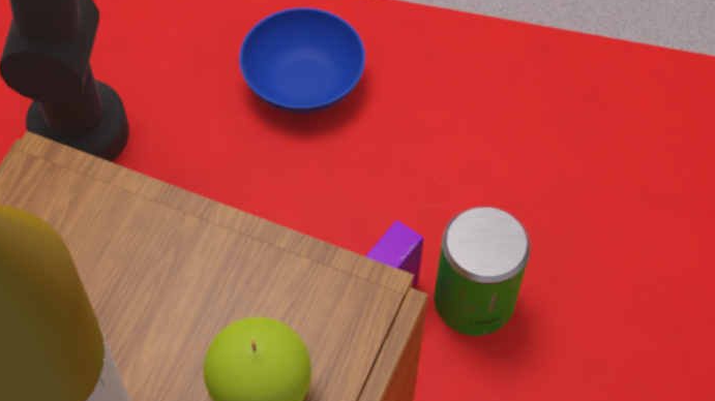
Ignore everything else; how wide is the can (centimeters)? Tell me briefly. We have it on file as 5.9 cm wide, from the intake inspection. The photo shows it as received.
5.9 cm
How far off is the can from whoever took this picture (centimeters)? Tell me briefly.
It's 83.3 cm away.
